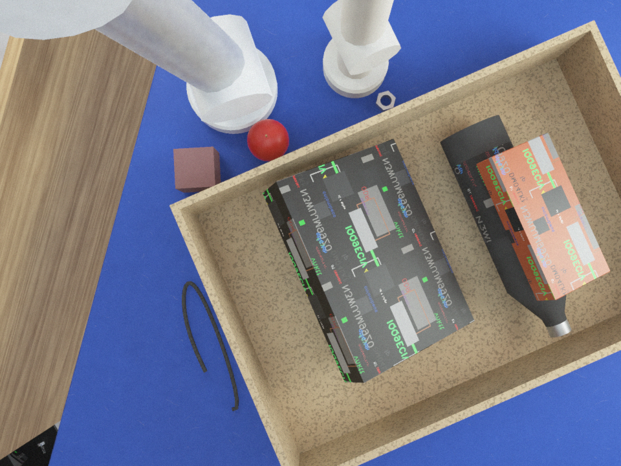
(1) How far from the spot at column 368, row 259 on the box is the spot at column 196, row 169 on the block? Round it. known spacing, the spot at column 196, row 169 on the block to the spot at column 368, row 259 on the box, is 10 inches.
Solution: 10 inches
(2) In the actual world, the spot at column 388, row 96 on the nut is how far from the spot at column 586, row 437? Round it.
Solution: 21 inches
